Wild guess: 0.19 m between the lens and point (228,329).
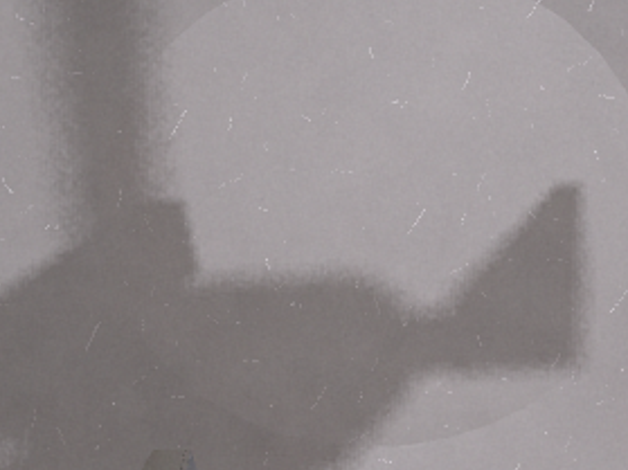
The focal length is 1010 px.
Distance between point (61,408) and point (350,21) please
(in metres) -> 0.103
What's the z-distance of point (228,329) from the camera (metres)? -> 0.224
